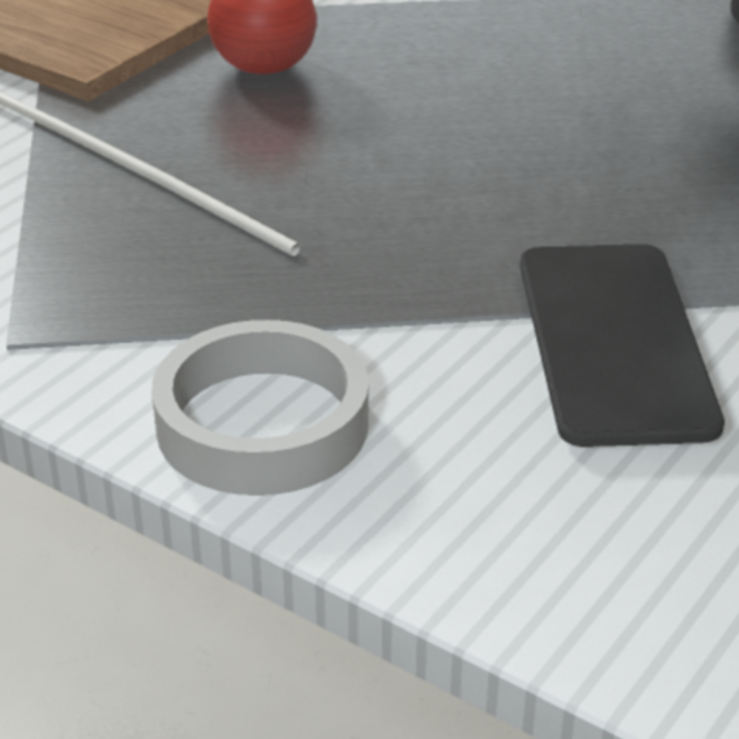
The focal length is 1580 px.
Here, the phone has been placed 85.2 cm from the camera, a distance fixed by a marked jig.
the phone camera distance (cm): 85.2
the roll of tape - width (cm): 10.6
